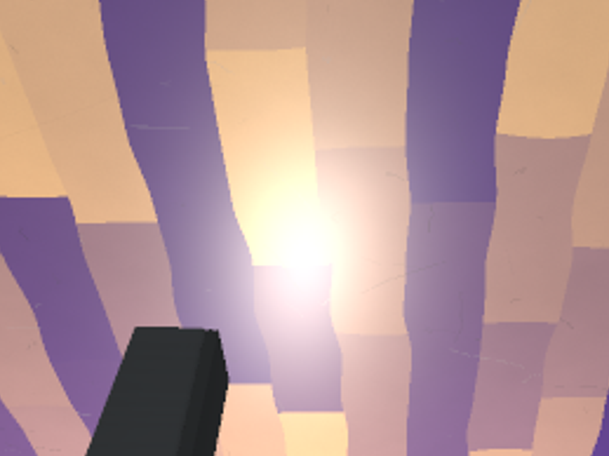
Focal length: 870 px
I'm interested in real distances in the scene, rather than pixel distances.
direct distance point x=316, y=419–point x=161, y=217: 0.129 m
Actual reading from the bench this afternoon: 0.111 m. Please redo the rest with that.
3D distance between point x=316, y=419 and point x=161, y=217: 0.111 m
